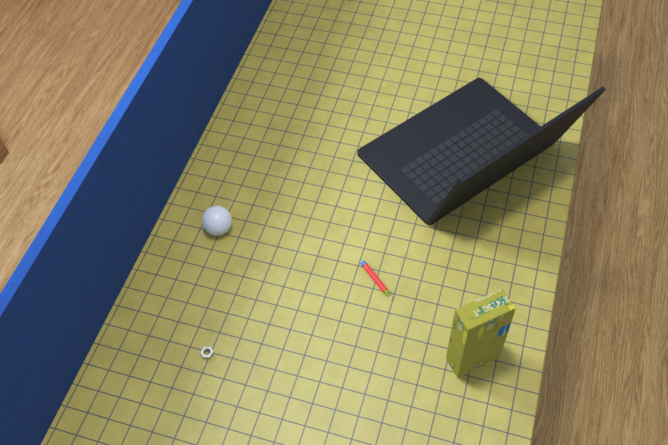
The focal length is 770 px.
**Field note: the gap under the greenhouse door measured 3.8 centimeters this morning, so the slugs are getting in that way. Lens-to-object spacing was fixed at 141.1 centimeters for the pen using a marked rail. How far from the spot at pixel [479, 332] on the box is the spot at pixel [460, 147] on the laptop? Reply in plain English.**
Going straight from the spot at pixel [460, 147] on the laptop to the spot at pixel [479, 332] on the box covers 50.7 centimeters.

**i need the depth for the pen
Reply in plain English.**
The pen sits 141.1 centimeters from the camera.

